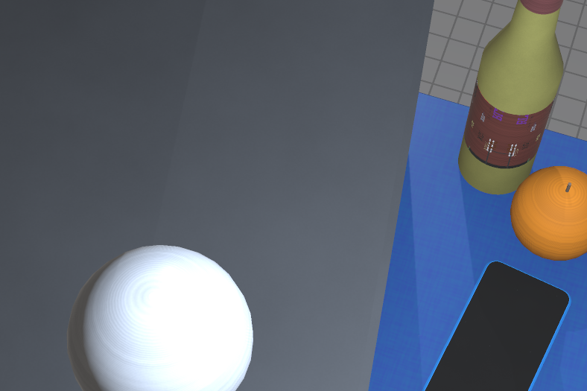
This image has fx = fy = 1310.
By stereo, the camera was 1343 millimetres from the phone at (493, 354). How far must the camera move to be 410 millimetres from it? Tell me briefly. It works out to 933 millimetres.
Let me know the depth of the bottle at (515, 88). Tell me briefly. The camera is 1285 millimetres from the bottle at (515, 88).
